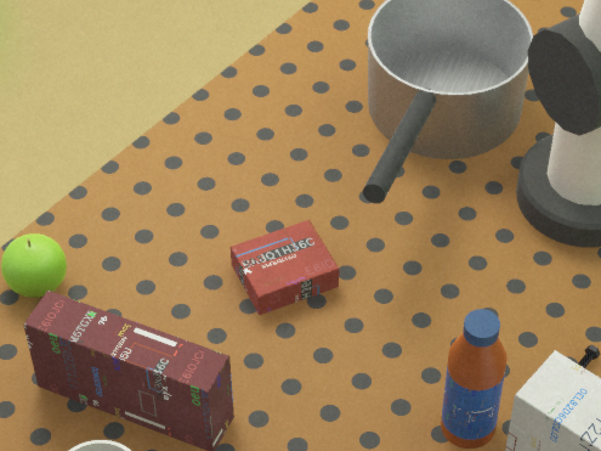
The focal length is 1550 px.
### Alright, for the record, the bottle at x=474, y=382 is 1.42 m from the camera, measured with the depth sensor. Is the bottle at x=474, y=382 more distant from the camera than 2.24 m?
no

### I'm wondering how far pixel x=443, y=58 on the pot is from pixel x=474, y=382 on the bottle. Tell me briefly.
Straight line: 0.56 m.

